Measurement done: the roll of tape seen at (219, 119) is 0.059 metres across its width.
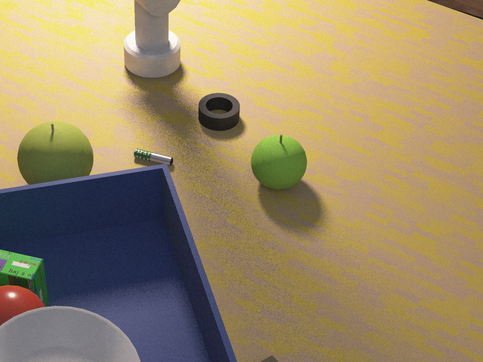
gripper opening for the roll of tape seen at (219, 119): 0.059 metres.
